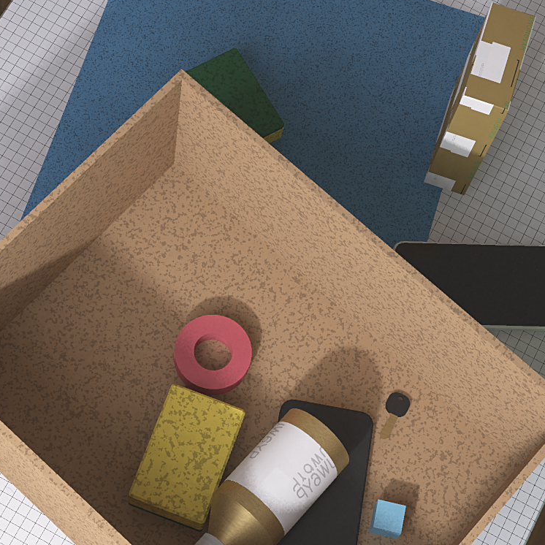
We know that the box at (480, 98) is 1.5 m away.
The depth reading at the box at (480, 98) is 1.5 m.
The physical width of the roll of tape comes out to 0.07 m.
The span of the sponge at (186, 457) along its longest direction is 0.12 m.
